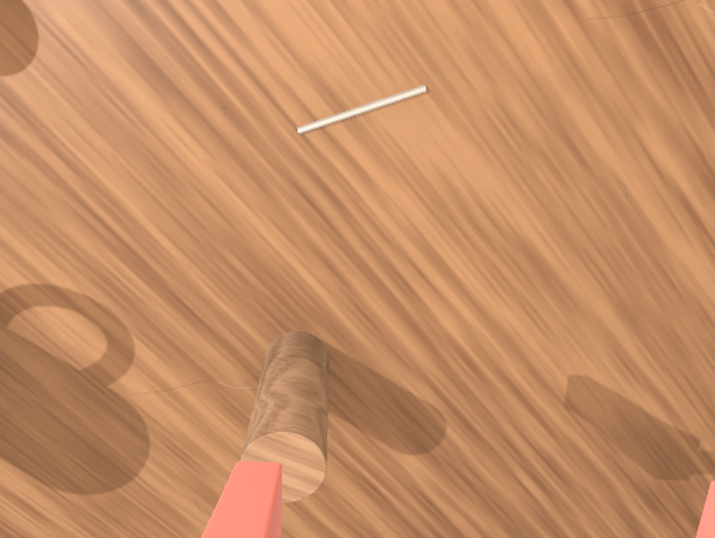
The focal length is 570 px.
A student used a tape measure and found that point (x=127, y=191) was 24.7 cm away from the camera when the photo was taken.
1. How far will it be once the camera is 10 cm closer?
14.7 cm
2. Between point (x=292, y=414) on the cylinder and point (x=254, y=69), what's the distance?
13.8 cm
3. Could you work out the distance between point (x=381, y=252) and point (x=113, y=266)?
12.2 cm
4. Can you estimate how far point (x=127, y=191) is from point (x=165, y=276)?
4.2 cm
